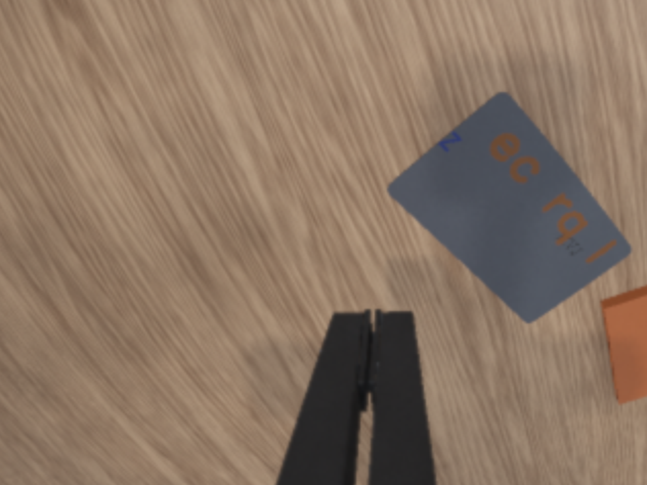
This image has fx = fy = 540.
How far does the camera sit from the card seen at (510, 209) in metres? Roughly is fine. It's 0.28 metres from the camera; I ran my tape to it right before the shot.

0.28 metres

